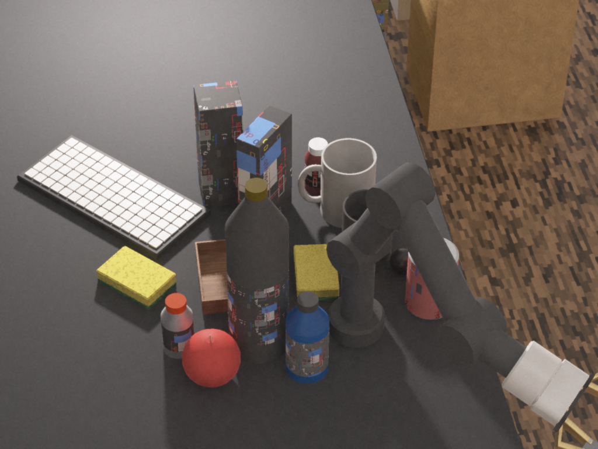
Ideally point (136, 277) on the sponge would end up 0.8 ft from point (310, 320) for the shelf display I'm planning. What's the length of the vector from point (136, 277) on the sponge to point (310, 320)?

About 1.1 ft.

